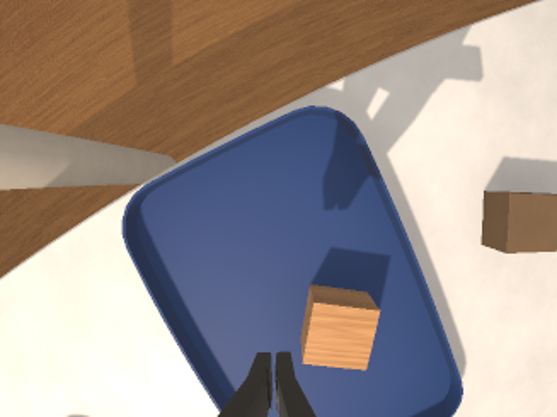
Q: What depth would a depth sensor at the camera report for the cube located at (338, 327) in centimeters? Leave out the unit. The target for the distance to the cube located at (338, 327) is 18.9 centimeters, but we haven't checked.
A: 22.5
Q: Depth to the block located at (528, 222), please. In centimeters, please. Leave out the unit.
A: 22.3
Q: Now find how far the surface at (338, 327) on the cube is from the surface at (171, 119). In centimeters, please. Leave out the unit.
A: 106.7
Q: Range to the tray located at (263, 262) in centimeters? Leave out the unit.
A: 26.6
